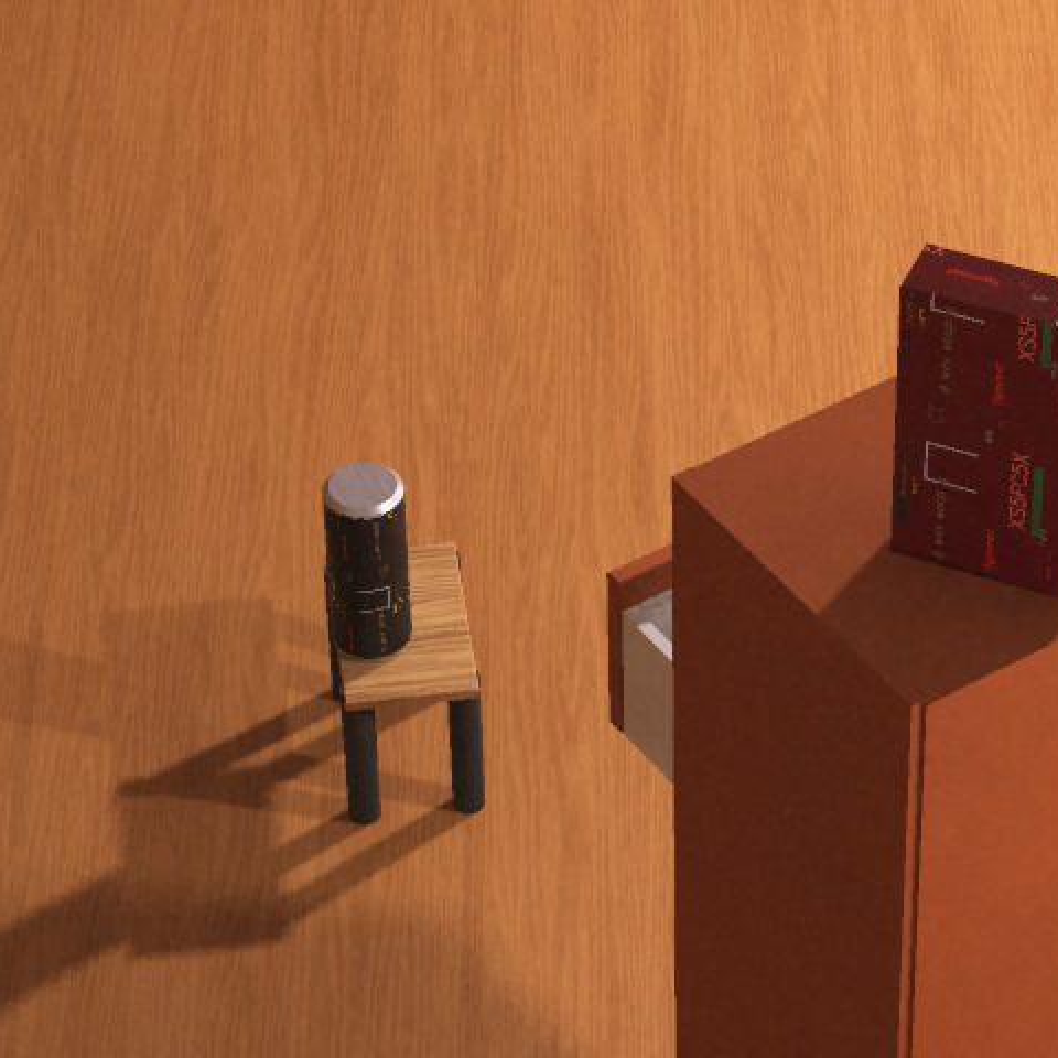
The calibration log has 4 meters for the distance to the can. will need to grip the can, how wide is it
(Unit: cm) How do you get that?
Depth = 400.0 cm (your figure)
Opposite edges: (328, 563), (407, 558)
Span in pixels = sqrt((407 - 328)**2 + (563 - 558)**2) = 79 px
Focal length ~ 4780 px
True span = depth * span in pixels / focal length = 400.0 * 79 / 4780 = 6.6 cm
